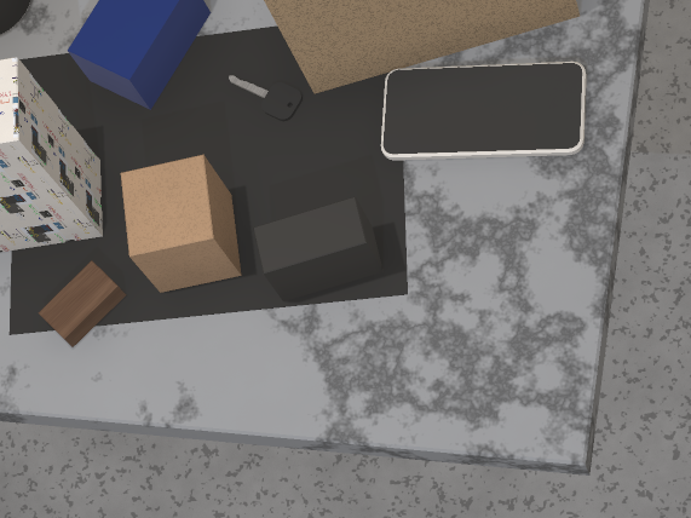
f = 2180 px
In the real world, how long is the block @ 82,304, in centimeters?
5

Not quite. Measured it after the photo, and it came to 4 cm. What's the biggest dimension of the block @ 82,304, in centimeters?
4

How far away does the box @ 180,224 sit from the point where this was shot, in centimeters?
112

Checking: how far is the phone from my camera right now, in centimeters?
115

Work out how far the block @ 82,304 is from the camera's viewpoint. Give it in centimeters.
116

